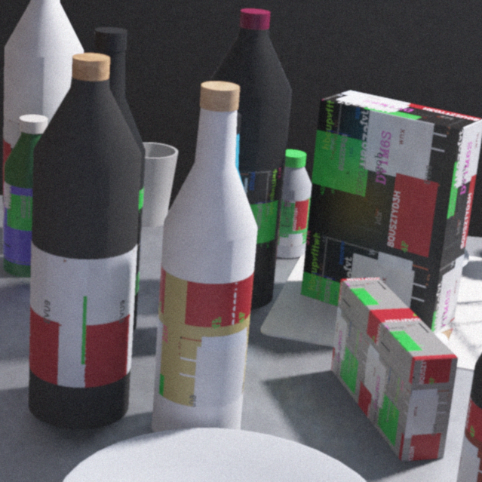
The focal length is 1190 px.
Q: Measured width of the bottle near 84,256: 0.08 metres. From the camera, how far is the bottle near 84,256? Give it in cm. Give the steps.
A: Real span ~ 8.0 cm (as stated)
Edges: (31, 239), (136, 242)
Apparent span = sqrt((136 - 31)**2 + (242 - 239)**2) = 105 px
Depth = focal length * real span / apparent span = 1190 * 8.0 / 105 = 90.7 cm
